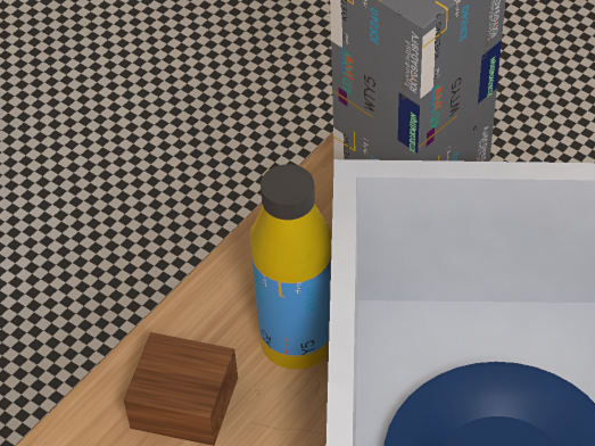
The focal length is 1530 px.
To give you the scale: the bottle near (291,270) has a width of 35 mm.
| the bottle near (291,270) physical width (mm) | 35 |
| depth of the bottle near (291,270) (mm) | 687 |
